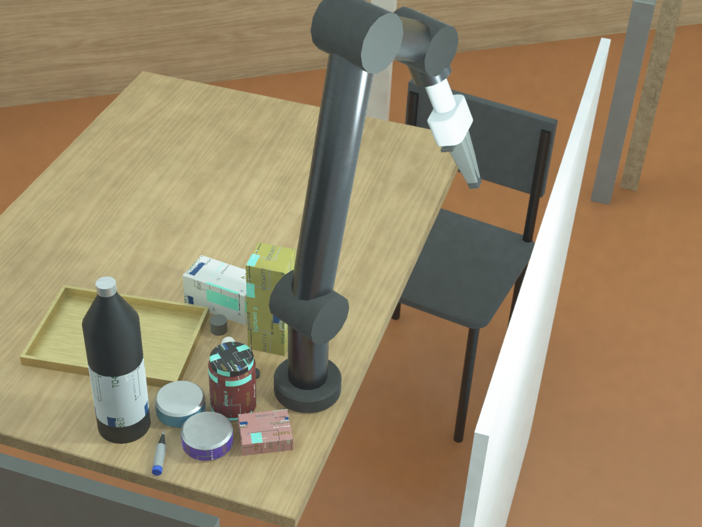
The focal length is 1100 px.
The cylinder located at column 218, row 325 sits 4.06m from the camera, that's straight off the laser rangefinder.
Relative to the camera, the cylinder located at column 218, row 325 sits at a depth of 4.06m.
